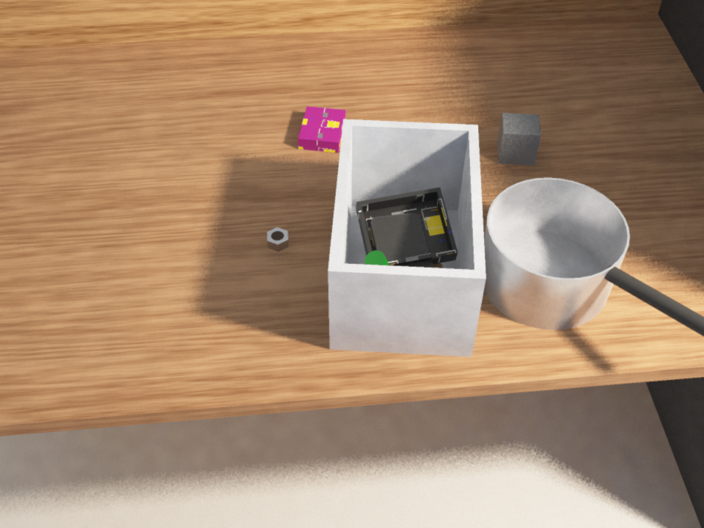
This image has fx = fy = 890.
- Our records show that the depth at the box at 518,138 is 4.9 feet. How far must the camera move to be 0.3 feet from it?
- 4.6 feet
